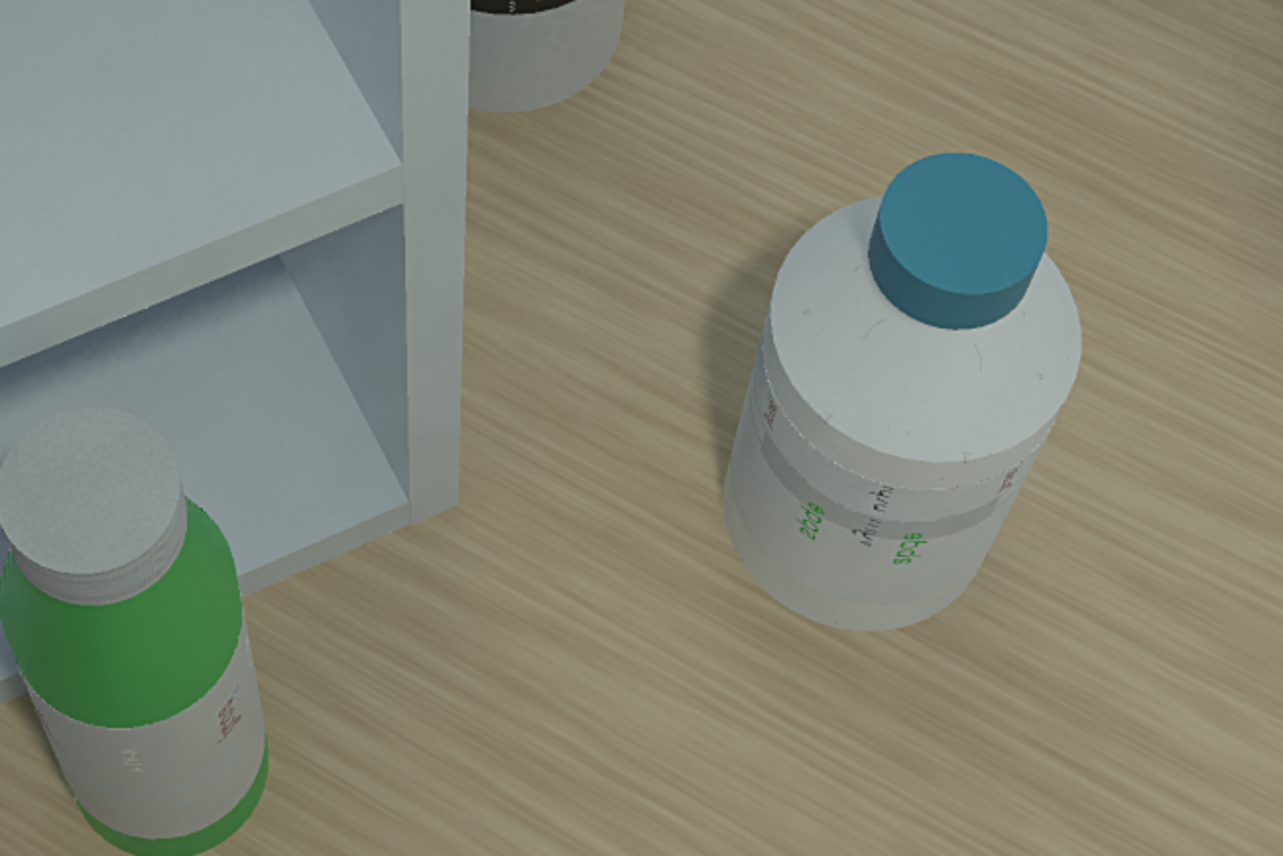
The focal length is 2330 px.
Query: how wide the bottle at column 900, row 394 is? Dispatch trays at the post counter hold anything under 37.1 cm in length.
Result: About 5.8 cm across.
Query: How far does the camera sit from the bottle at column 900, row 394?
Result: Maybe 43.2 cm.
